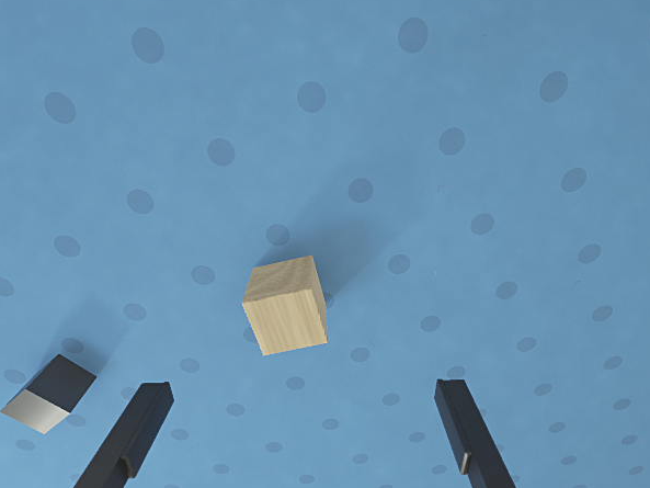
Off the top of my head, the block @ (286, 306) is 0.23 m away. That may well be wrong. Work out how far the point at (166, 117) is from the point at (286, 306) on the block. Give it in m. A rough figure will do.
0.12 m.
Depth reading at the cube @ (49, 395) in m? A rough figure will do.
0.23 m.
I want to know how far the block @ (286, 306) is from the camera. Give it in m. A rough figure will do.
0.19 m.
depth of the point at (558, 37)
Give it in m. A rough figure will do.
0.17 m.
